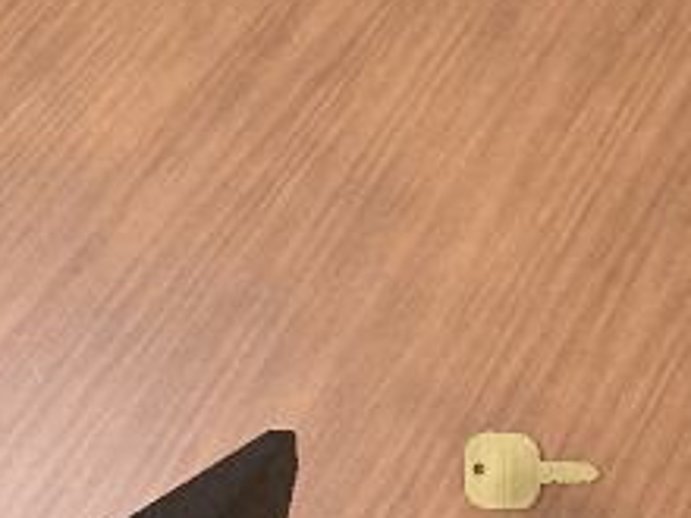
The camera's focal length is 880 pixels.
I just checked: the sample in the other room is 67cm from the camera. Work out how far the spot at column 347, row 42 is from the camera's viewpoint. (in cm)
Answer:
34.3cm
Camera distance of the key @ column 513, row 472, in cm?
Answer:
27.7cm
